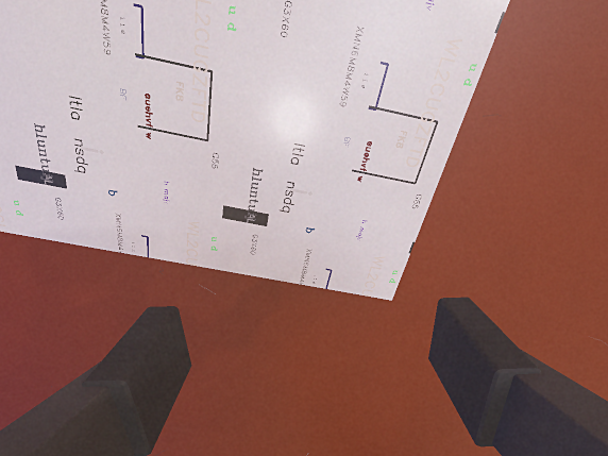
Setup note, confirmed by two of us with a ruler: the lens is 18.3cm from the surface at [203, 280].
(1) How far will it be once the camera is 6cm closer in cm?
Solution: 12.3cm
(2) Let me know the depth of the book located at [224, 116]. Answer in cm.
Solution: 13.6cm
